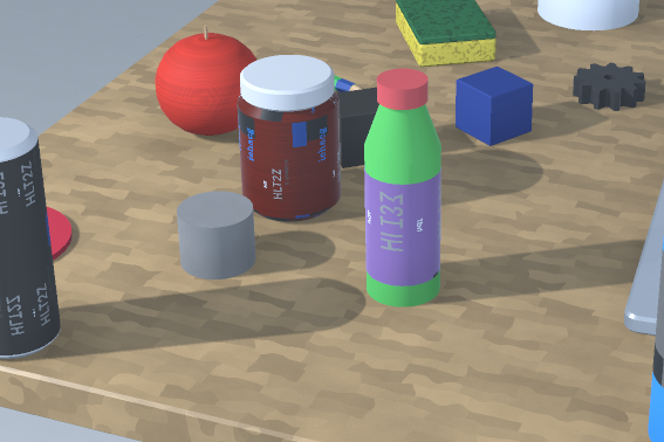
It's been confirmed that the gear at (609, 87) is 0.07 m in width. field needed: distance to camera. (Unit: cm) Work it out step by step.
True size ≈ 7.0 cm (as stated)
Opposite edges: (573, 87), (644, 87)
Size in pixels = 644 - 573 = 71 px
Focal length ≈ 1610 px
Depth = focal length · true size / size in pixels = 1610 · 7.0 / 71 = 158.7 cm
